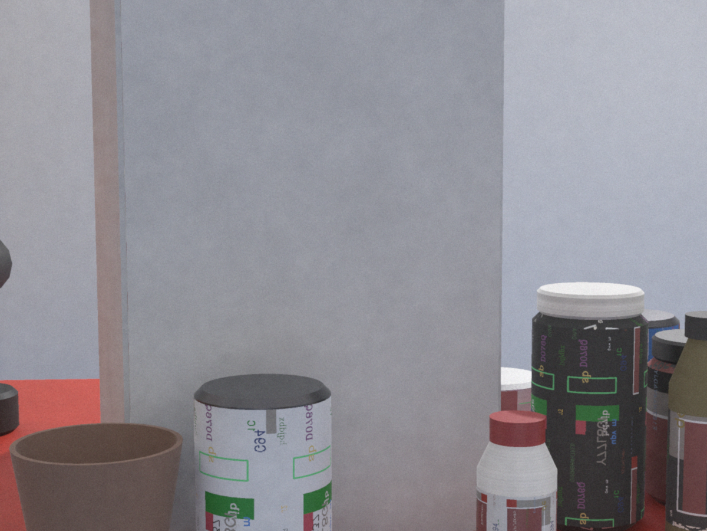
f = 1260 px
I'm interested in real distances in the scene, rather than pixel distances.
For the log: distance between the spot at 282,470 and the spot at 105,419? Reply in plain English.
Looks like 26.2 centimeters.
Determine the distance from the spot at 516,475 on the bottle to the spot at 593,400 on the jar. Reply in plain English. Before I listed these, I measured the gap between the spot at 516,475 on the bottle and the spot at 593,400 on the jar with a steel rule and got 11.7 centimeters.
I'll go with the given 11.7 centimeters.
